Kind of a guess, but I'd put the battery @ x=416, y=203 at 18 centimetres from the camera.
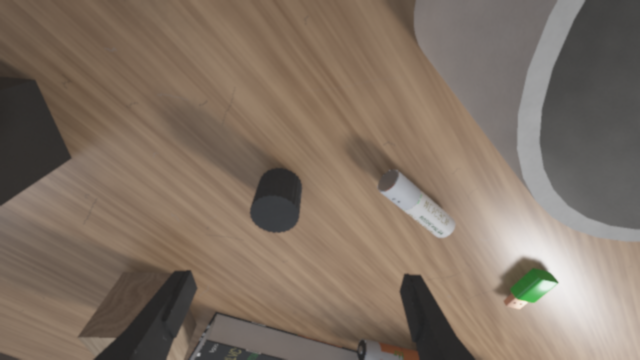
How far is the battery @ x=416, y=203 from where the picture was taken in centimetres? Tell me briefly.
Around 15 centimetres.
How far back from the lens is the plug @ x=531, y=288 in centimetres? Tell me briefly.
It's 19 centimetres away.
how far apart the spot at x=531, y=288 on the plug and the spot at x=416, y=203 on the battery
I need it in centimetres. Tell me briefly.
Somewhere around 12 centimetres.
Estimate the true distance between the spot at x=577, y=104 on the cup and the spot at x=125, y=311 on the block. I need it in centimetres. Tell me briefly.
Just about 24 centimetres.
